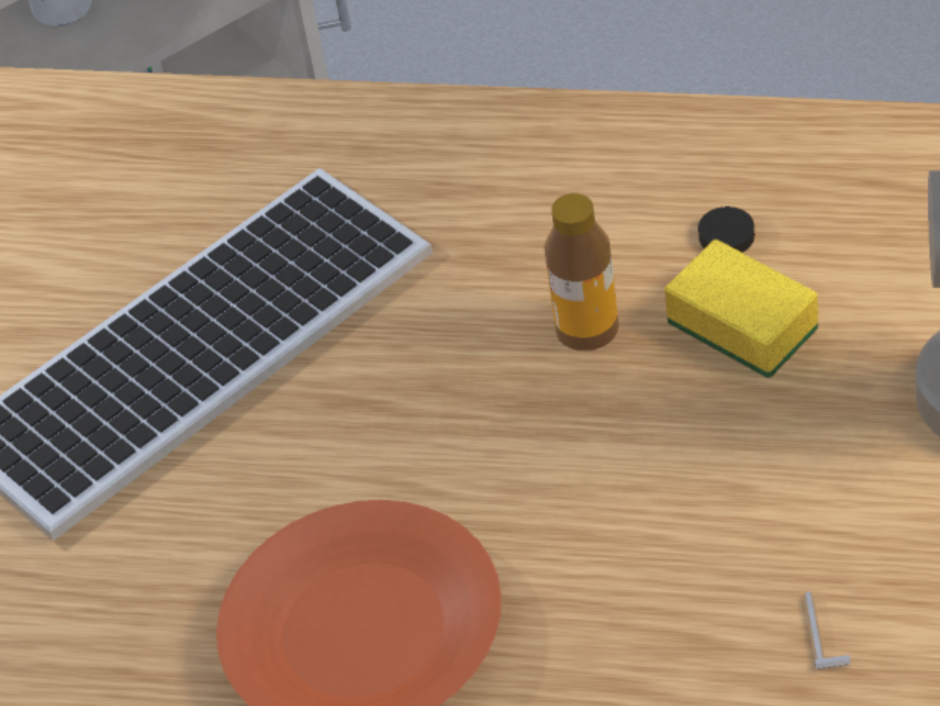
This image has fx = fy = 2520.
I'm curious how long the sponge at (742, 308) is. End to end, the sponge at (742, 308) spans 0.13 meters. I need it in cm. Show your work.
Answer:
Actual size = 13.0 cm, as given
No estimate is needed, so the answer is 13.0 cm.
